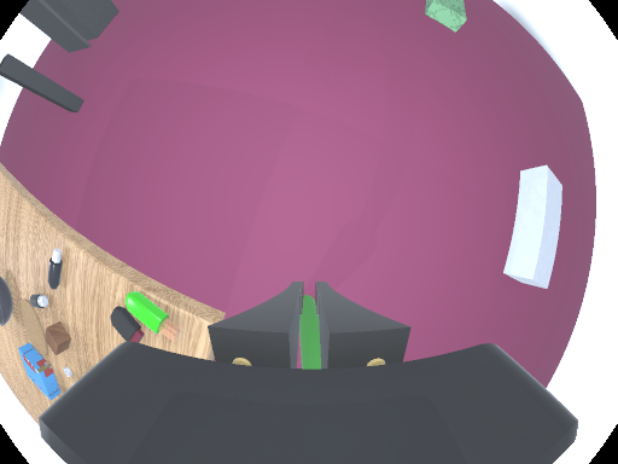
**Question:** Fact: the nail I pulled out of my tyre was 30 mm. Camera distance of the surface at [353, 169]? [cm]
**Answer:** 110 centimetres.

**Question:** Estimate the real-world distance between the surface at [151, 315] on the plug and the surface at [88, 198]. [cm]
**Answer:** 162.1 centimetres.

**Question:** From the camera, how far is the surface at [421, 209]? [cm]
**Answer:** 113.2 centimetres.

